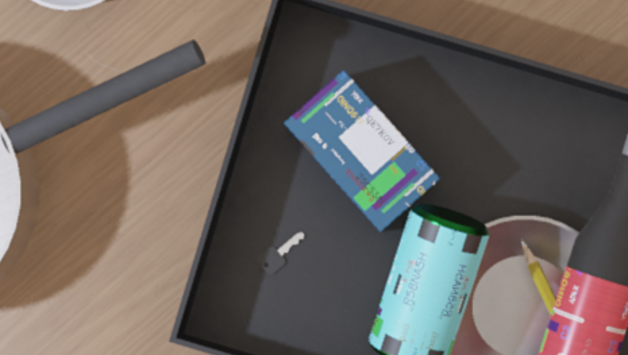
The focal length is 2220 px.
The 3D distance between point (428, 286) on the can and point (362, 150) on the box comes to 0.12 metres.
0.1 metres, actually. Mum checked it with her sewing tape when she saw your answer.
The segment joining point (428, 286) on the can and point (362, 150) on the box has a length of 0.1 metres.
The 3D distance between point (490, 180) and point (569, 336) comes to 0.14 metres.
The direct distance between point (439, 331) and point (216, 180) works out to 0.19 metres.
